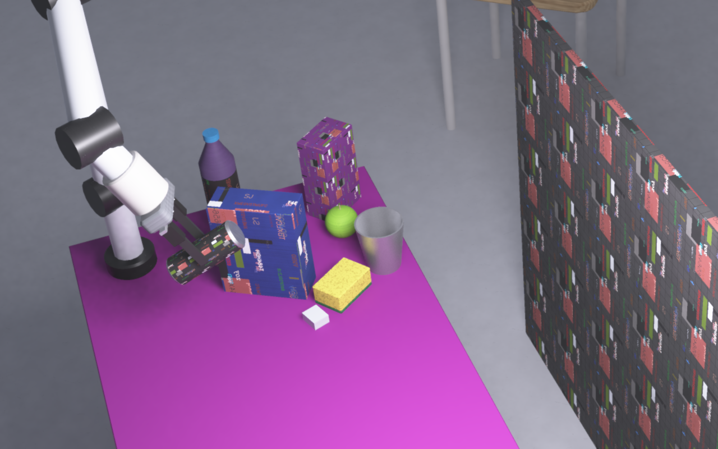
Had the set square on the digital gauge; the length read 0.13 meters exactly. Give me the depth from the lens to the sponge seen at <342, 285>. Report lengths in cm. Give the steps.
Real size ≈ 10.3 cm
Edge pixels: (322, 304), (362, 265)
Apparent size = sqrt((362 - 322)^2 + (304 - 265)^2) = 56 px
Focal length ≈ 1400 px
Depth = focal length * real size / apparent size = 1400 * 10.3 / 56 = 257.5 cm
